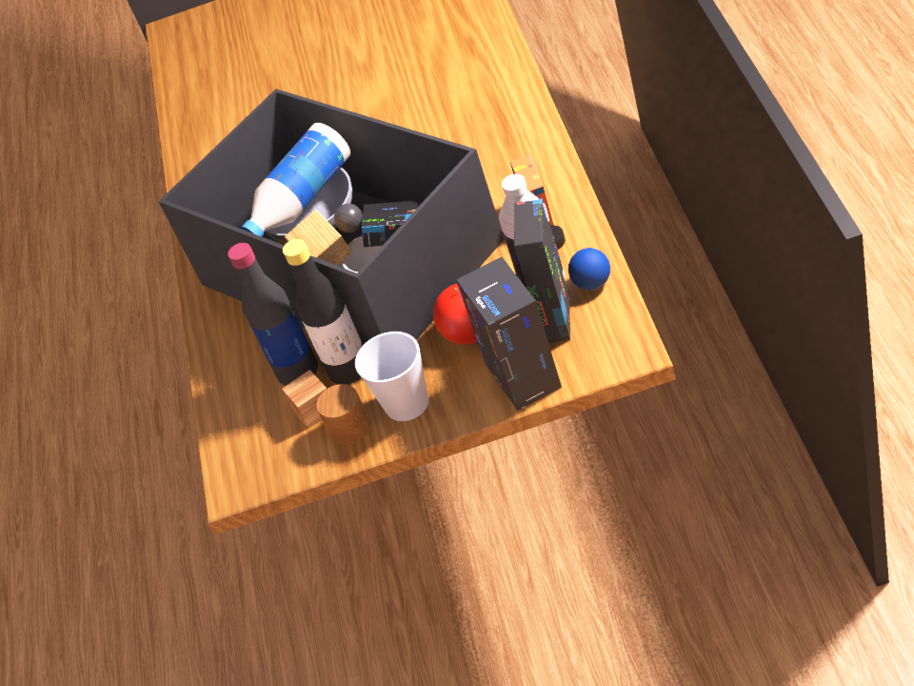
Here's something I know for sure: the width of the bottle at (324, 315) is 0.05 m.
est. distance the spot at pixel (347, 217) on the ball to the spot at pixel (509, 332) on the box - 0.3 m
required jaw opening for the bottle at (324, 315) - 0.05 m
